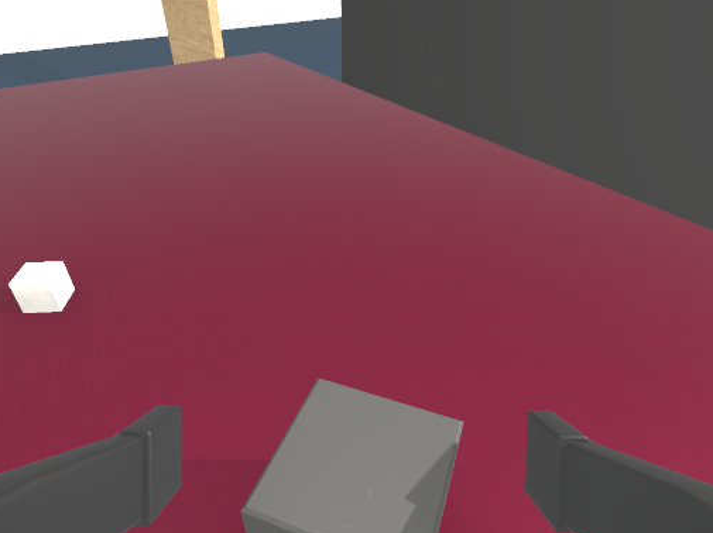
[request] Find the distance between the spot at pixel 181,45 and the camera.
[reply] 189.7 cm
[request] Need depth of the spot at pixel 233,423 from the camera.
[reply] 21.8 cm
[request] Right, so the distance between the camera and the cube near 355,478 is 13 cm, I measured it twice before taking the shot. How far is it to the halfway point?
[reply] 6.5 cm
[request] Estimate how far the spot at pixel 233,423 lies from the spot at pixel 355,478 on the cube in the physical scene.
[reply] 8.8 cm
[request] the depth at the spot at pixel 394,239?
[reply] 32.2 cm
